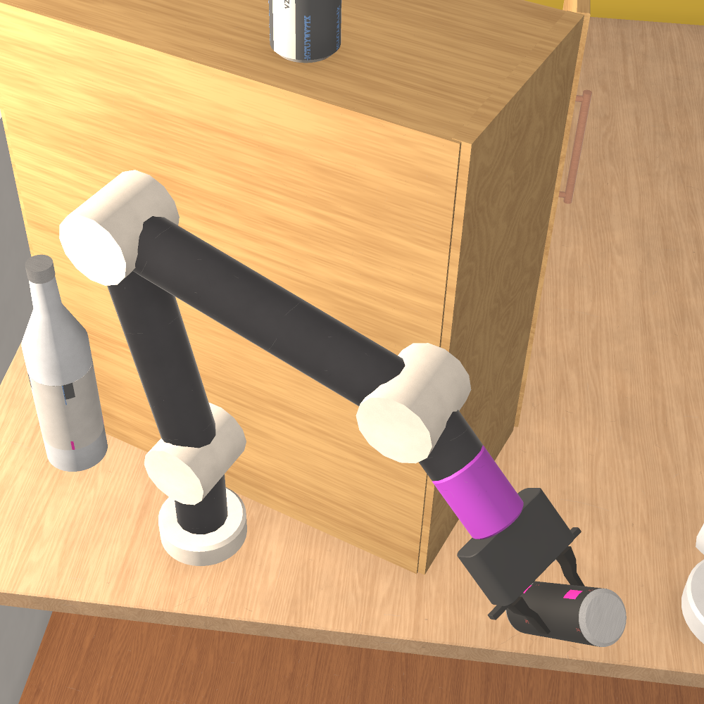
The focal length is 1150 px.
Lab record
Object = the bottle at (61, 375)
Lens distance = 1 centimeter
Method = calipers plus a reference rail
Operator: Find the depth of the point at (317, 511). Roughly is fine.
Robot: 136 centimeters
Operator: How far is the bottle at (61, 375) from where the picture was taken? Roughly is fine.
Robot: That 1 centimeter doesn't fit this picture. I'd estimate 133 centimeters.
